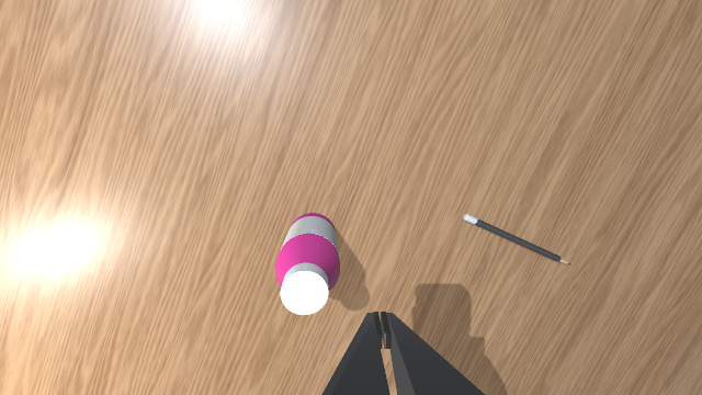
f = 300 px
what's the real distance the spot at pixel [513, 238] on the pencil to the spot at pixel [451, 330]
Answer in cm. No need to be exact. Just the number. 13
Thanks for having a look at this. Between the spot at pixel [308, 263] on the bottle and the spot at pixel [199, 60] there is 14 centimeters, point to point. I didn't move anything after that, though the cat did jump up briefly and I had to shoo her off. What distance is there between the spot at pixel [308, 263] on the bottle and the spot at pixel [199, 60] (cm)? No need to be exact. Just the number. 14
